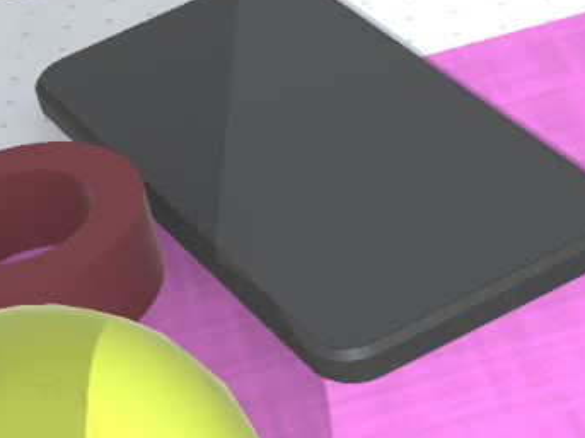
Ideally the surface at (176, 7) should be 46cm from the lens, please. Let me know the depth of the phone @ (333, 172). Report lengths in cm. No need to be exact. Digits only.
47
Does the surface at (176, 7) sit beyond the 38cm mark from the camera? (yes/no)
Yes.
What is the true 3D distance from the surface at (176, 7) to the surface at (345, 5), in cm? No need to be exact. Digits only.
4
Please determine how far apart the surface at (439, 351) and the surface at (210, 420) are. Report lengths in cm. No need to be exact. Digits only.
10
